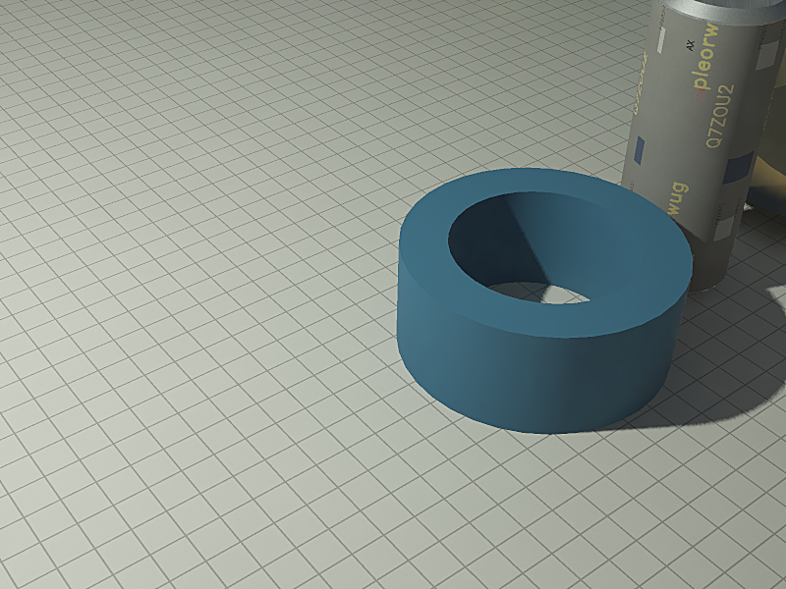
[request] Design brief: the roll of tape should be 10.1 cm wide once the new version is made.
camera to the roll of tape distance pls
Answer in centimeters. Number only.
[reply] 38.3
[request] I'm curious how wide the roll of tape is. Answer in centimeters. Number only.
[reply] 10.9
